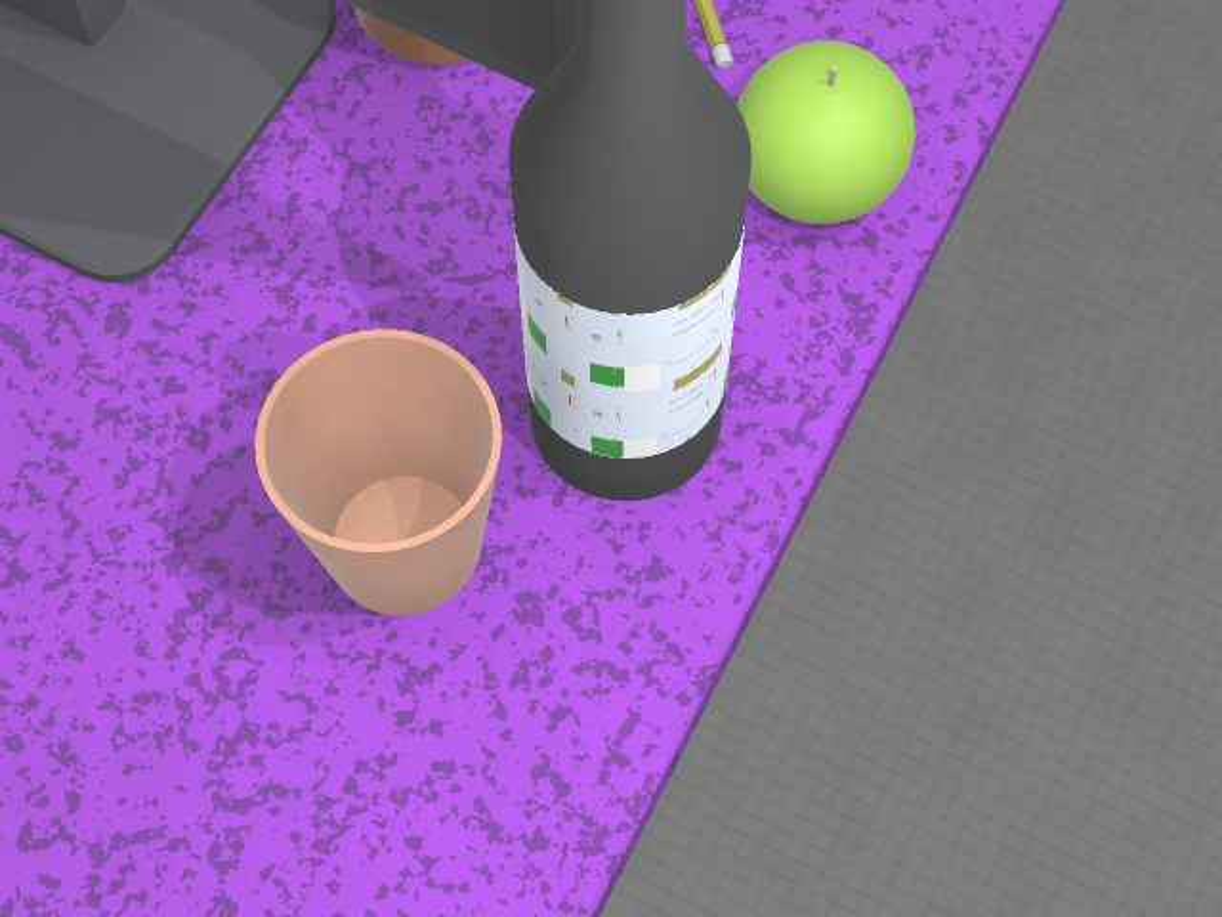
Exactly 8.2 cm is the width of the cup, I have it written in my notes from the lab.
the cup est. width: 8.2 cm
